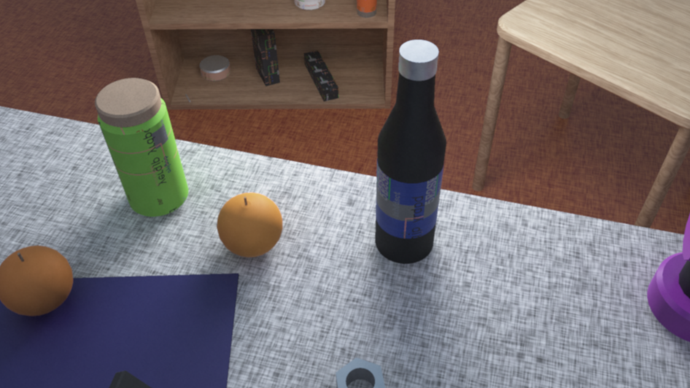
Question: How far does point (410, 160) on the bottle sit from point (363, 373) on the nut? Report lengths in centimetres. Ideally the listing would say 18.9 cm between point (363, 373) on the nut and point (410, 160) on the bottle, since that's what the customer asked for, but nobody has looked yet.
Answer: approximately 18.6 cm

